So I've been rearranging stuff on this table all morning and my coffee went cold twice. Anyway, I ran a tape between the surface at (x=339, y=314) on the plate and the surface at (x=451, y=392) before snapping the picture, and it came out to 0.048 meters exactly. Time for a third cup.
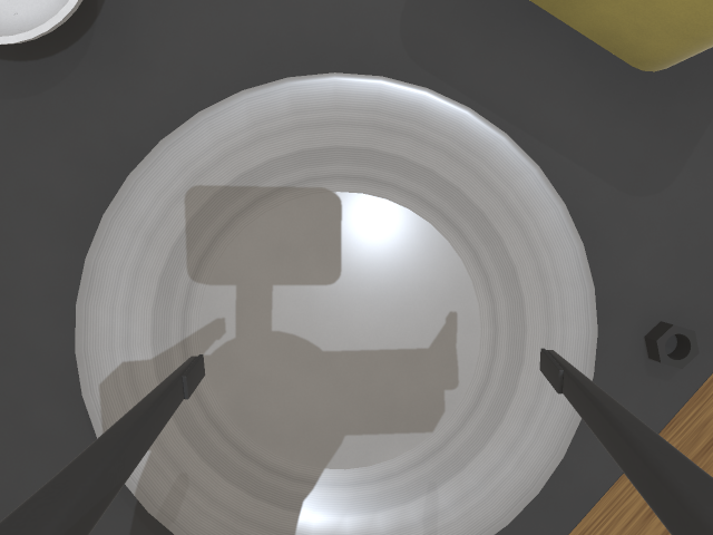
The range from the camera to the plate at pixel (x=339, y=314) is 0.181 meters.
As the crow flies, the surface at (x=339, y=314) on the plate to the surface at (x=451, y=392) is 0.048 meters.
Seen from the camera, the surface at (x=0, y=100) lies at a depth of 0.173 meters.
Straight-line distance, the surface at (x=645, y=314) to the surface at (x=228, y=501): 0.159 meters.
